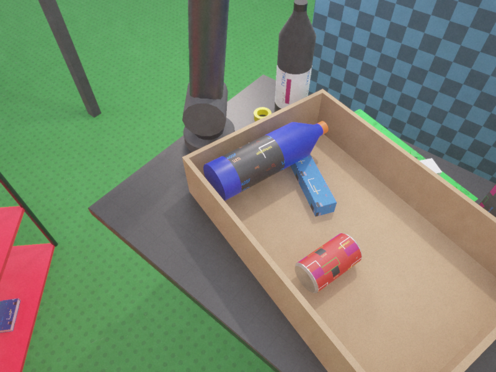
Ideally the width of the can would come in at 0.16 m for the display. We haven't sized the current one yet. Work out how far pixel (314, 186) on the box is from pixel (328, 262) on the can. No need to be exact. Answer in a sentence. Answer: The vector from pixel (314, 186) on the box to pixel (328, 262) on the can has a length of 0.2 m.
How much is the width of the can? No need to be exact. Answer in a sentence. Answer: The span of the can from edge to edge is 0.06 m.
